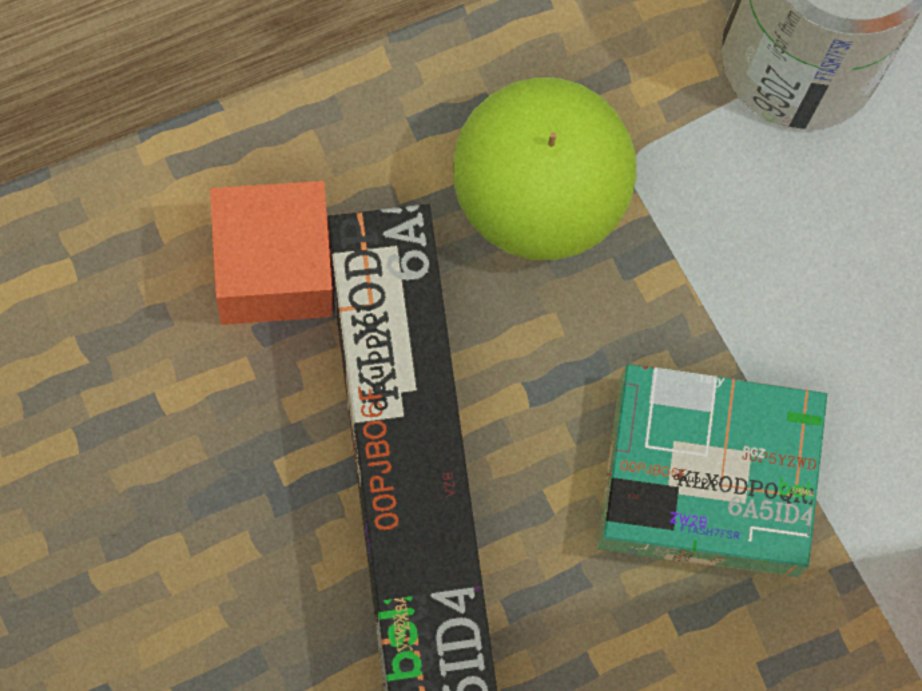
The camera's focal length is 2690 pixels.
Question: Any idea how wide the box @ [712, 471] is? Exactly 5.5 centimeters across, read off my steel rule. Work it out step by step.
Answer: Real size = 5.5 cm (given)
There's nothing to calculate: the width is 5.5 cm.
